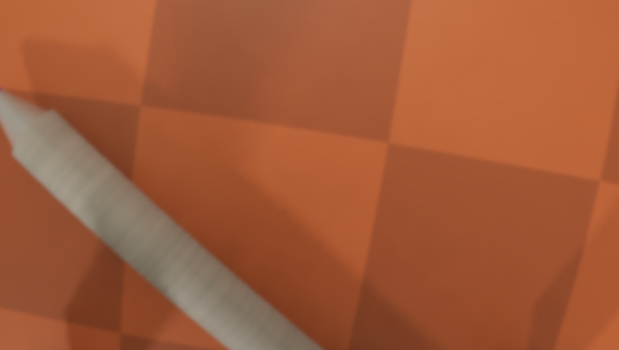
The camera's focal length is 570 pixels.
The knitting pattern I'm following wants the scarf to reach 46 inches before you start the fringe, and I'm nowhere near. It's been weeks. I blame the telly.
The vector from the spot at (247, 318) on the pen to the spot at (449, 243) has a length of 1.5 inches.
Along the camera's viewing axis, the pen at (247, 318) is 3.6 inches out.
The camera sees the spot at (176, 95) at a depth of 3.7 inches.
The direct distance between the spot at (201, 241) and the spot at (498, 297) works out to 2.2 inches.
